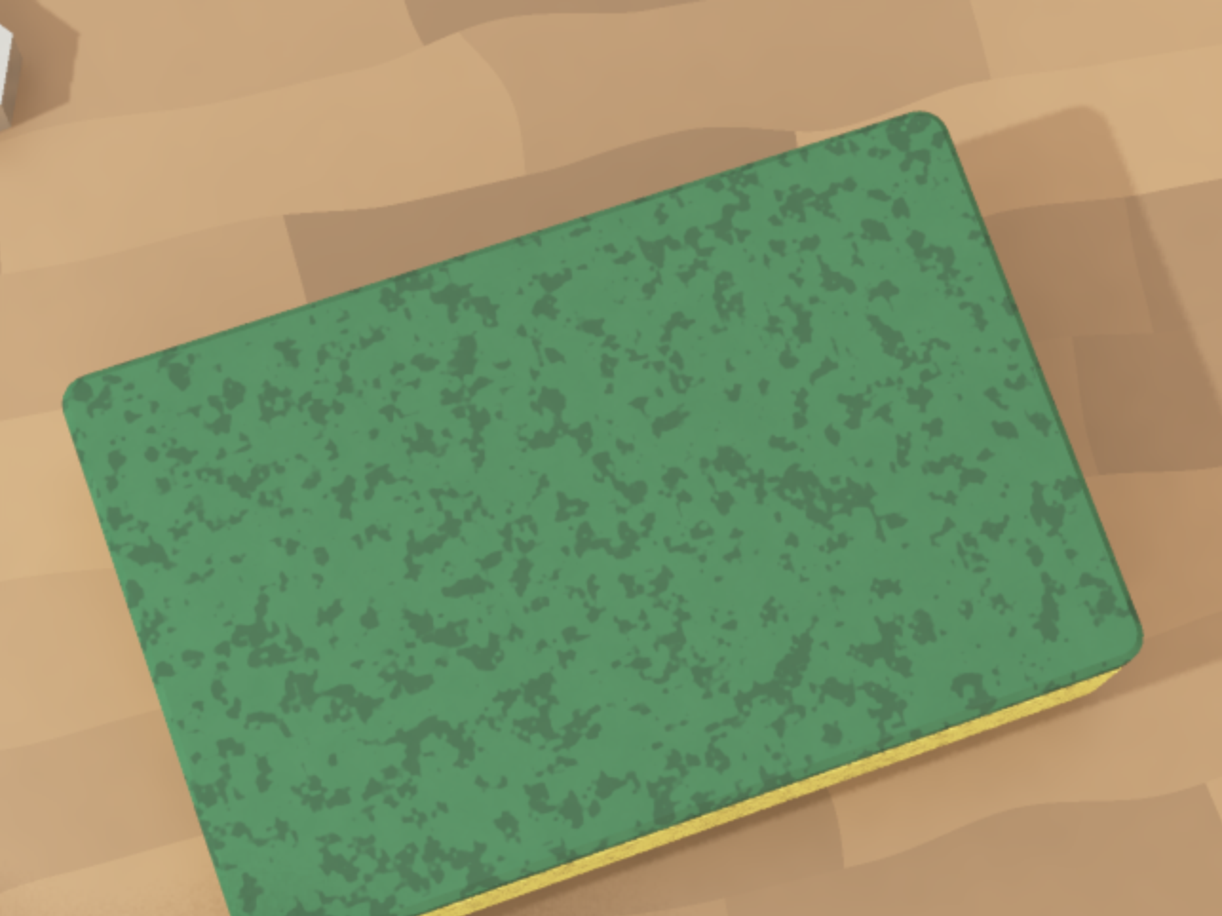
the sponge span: 0.11 m.
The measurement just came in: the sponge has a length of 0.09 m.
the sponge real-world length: 0.09 m.
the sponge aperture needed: 0.06 m.
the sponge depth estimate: 0.28 m.
